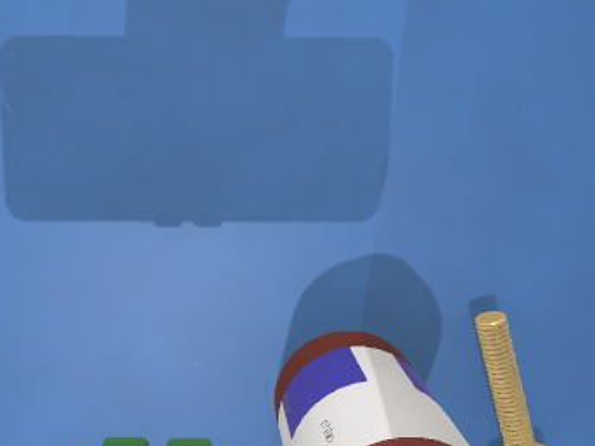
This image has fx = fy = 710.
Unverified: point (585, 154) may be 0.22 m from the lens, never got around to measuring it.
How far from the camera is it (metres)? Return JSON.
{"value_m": 0.243}

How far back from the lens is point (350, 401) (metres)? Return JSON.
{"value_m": 0.195}

